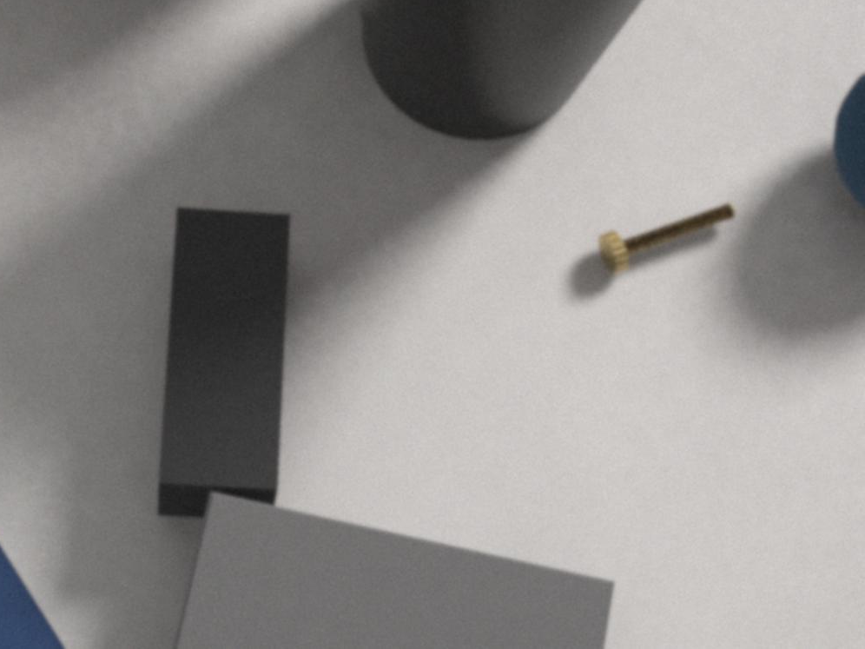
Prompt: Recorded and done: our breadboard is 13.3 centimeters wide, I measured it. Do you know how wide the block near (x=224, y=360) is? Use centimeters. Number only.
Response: 2.5

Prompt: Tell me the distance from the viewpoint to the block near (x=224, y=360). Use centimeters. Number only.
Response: 48.7

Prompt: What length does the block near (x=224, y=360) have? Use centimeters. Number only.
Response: 6.4

